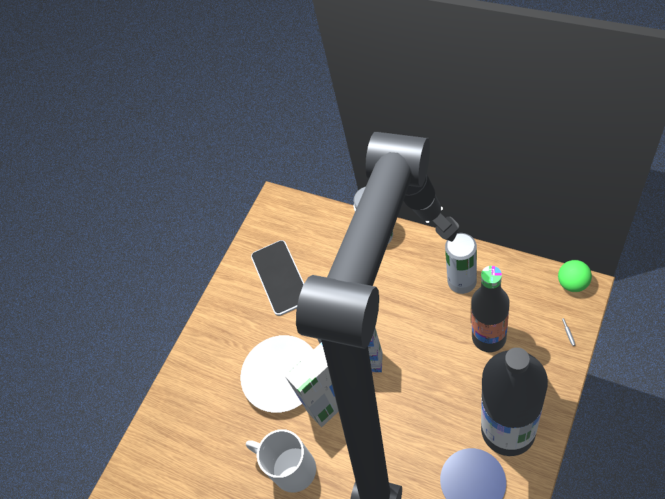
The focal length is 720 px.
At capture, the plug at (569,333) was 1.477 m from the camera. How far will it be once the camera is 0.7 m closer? 0.777 m
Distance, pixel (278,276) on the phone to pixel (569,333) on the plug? 0.644 m
